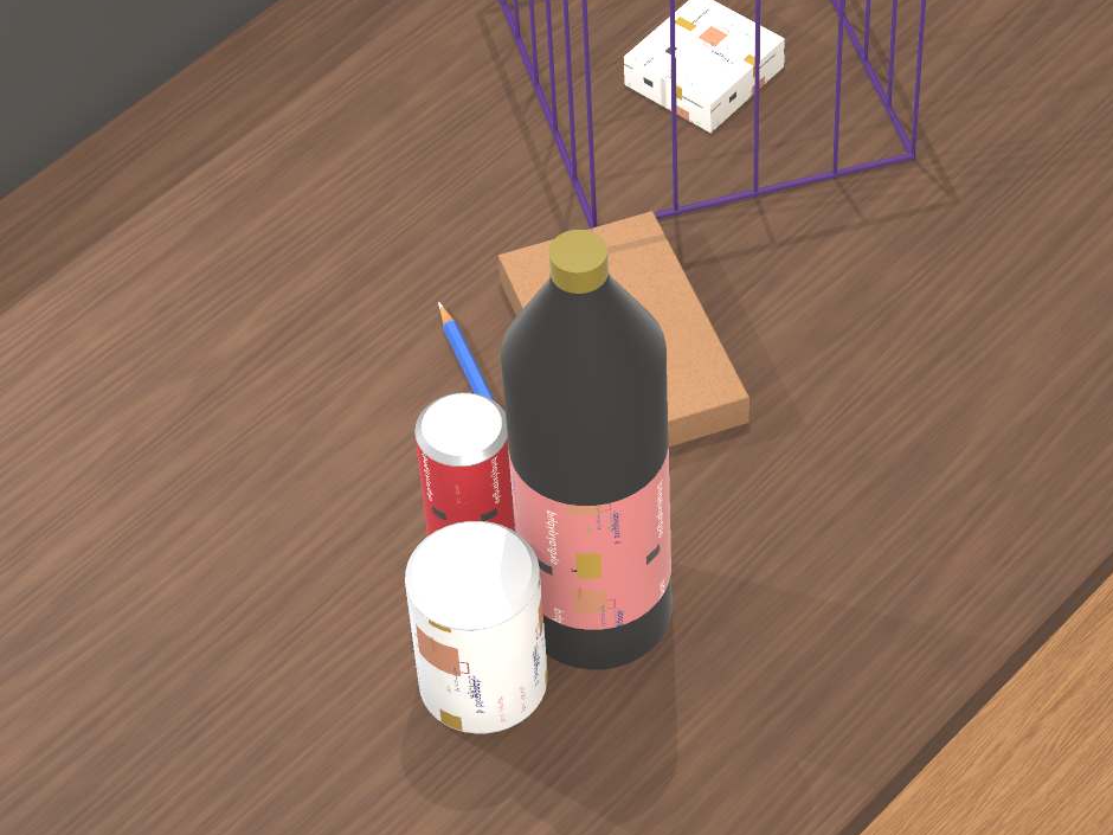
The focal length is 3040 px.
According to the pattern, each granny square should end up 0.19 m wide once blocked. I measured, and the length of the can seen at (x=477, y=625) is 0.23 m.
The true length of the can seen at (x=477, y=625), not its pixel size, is 0.23 m.
